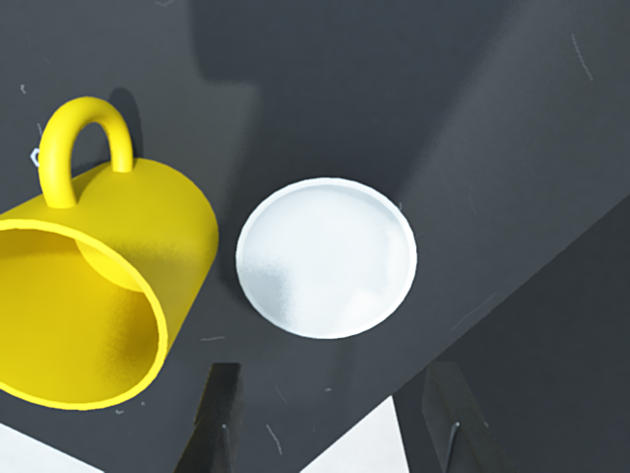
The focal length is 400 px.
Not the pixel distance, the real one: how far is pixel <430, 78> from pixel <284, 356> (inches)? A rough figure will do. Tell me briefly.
Close to 8 inches.

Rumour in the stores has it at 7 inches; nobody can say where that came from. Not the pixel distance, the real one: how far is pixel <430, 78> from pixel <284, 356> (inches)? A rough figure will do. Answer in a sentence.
It comes to 8 inches.

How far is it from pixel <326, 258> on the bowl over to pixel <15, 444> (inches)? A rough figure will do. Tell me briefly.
Roughly 59 inches.

